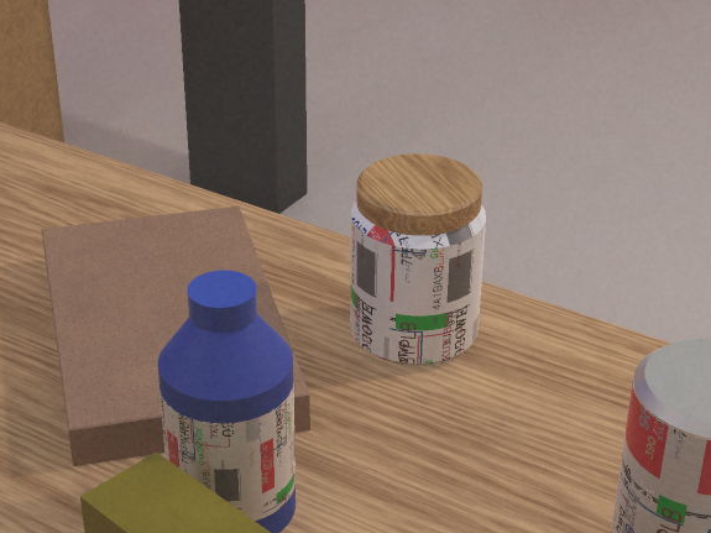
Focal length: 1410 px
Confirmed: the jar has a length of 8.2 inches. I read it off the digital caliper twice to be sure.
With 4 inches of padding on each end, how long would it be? 16.2 inches
